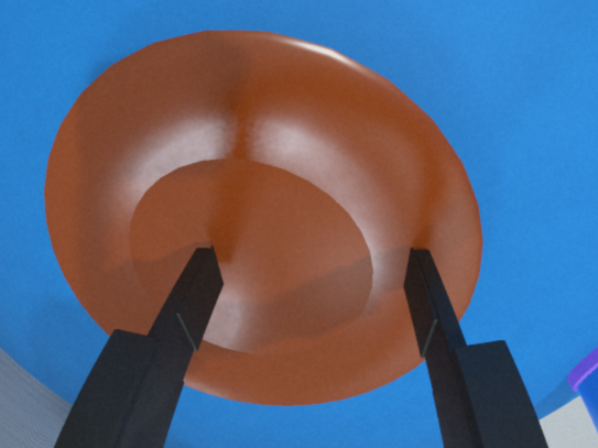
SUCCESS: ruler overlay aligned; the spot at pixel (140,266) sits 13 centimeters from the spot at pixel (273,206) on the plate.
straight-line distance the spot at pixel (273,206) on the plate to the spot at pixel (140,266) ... 13 centimeters
